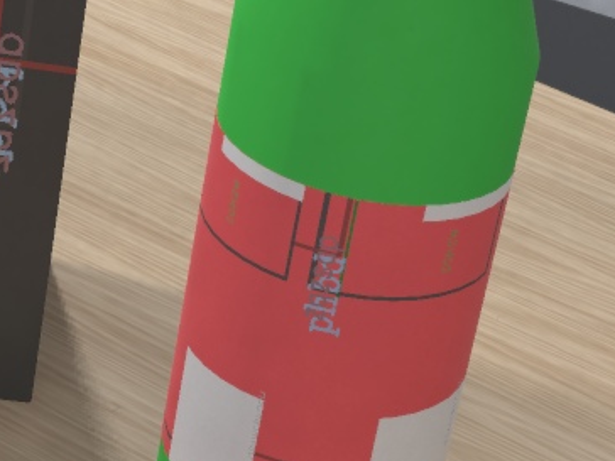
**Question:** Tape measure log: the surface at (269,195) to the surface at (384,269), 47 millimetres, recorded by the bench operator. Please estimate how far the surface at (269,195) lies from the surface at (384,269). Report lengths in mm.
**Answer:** 47

